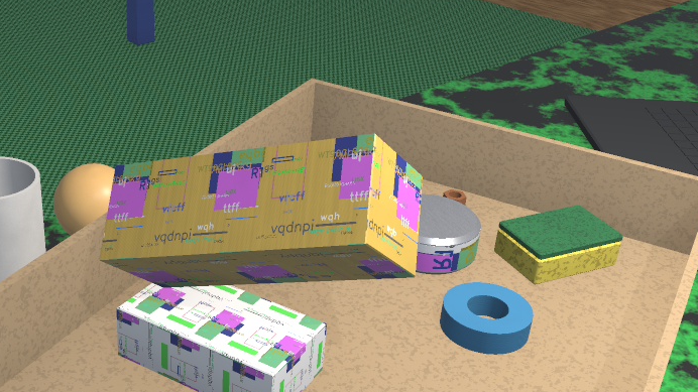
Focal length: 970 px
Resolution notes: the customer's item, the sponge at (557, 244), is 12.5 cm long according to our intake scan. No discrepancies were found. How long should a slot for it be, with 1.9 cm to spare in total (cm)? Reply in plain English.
Going by the figure you gave, it's 14.4 cm.

